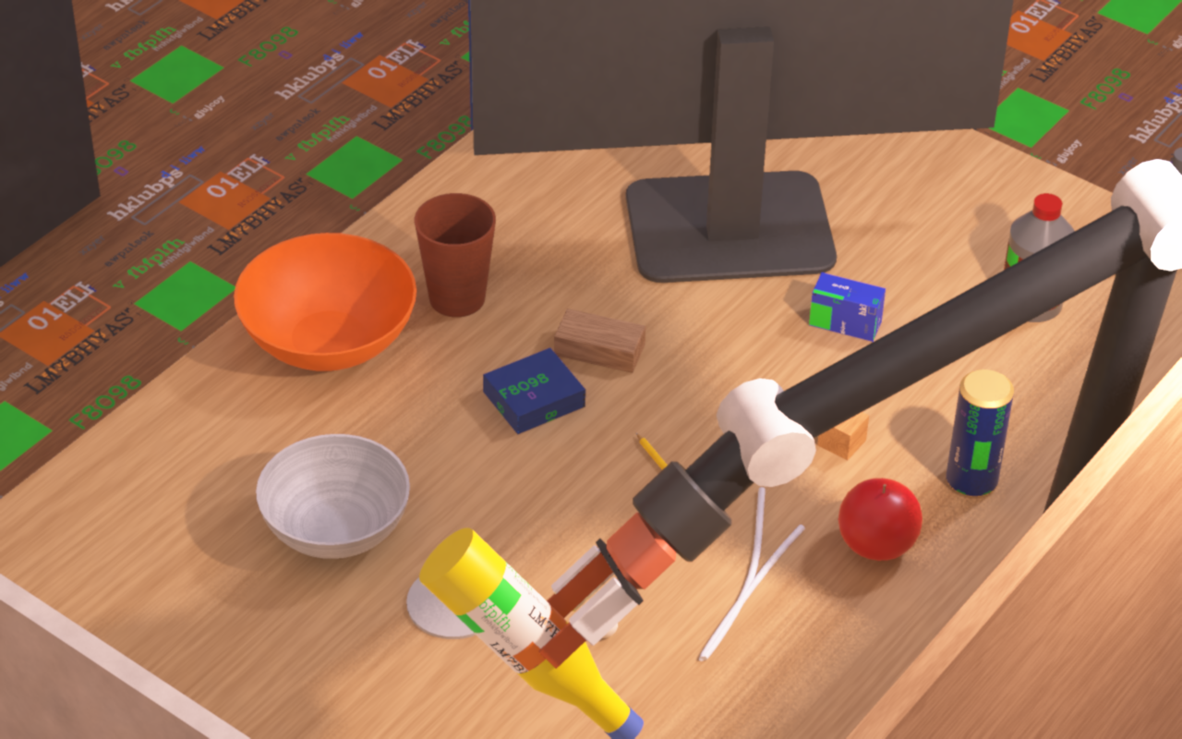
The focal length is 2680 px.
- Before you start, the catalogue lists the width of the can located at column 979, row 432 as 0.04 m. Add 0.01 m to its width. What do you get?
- 0.05 m
